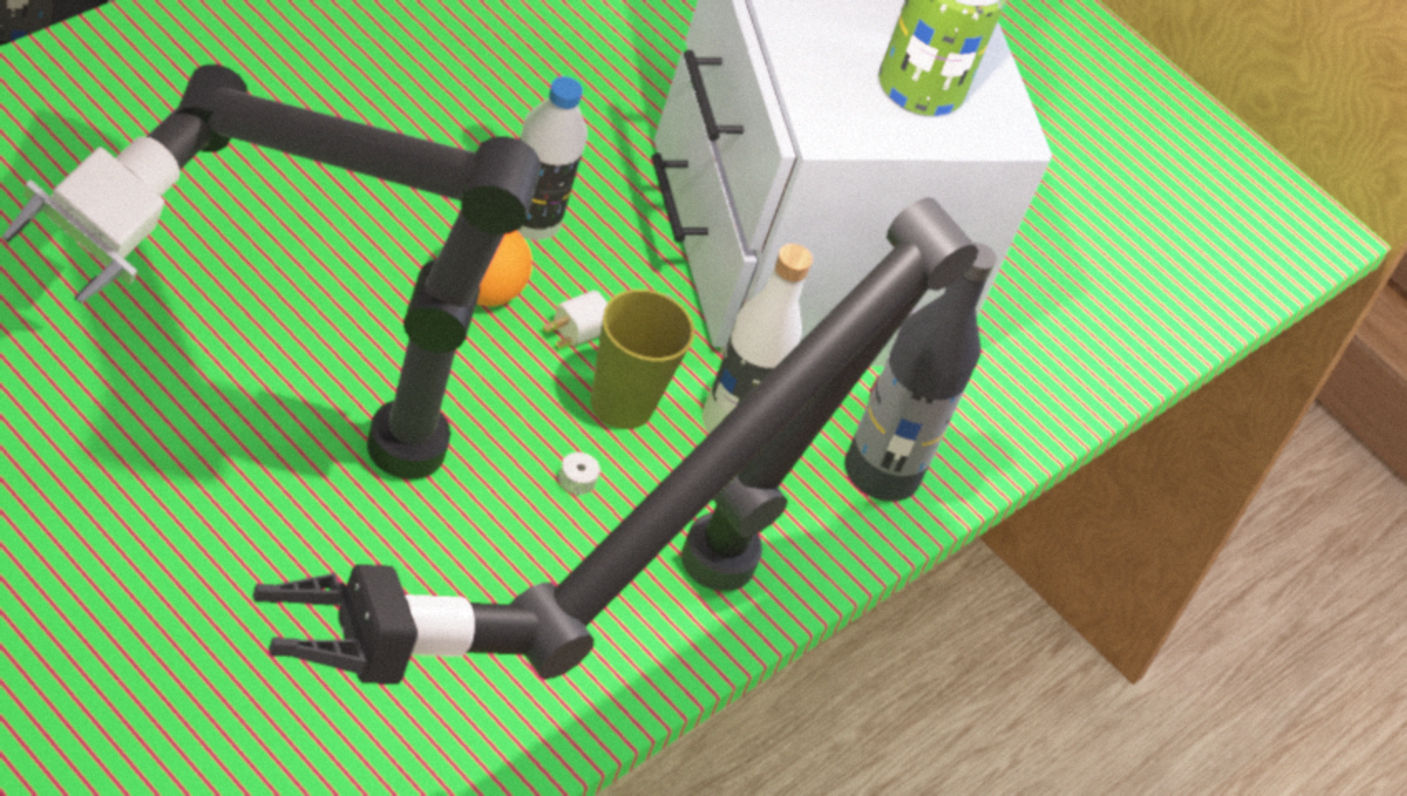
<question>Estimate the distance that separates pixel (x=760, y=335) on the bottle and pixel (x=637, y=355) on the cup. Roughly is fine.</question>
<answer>0.1 m.</answer>
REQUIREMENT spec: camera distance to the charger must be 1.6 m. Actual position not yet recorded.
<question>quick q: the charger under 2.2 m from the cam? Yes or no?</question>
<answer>No.</answer>
